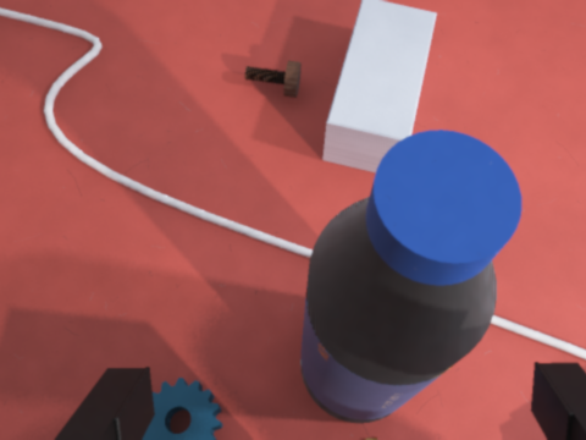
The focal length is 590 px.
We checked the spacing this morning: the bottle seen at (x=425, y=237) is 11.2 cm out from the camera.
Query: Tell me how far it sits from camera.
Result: 11.2 cm
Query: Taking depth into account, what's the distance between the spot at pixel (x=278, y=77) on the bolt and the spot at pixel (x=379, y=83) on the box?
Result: 6.1 cm
